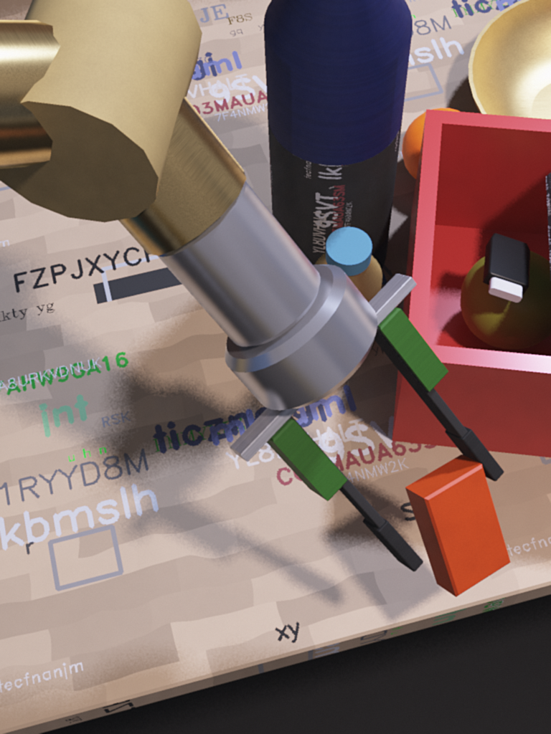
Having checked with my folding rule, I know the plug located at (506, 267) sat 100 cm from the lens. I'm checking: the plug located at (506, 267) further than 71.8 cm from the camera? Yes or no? Yes.
